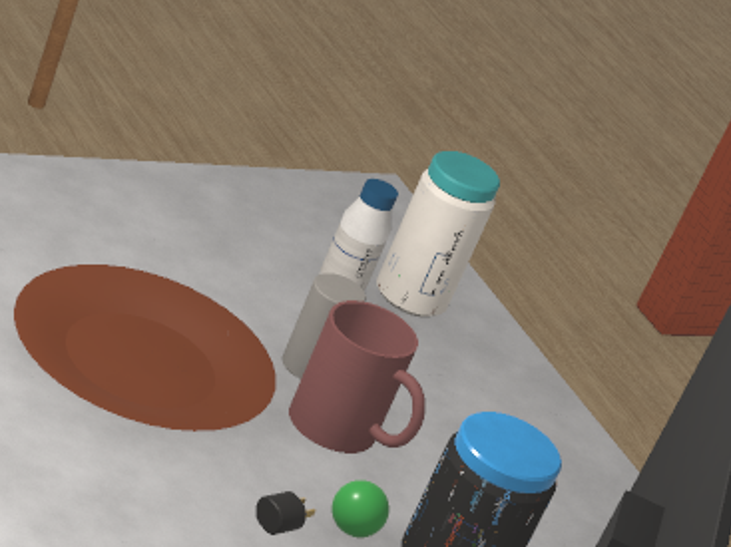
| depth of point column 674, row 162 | 4.24m |
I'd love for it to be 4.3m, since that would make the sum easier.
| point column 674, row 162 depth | 4.24m |
